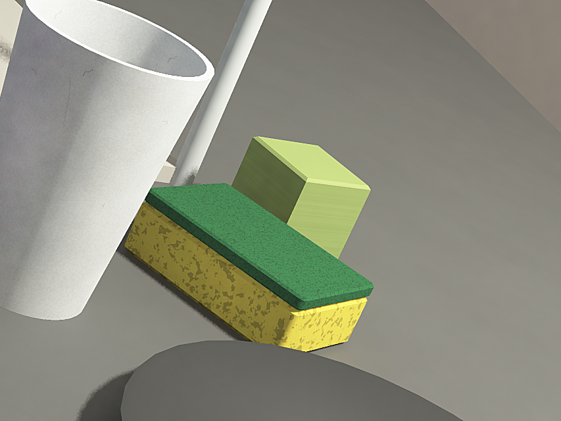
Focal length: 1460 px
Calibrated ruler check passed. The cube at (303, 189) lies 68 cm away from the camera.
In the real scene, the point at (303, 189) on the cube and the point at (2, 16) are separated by 25.5 cm, point to point.
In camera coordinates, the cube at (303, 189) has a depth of 68 cm.
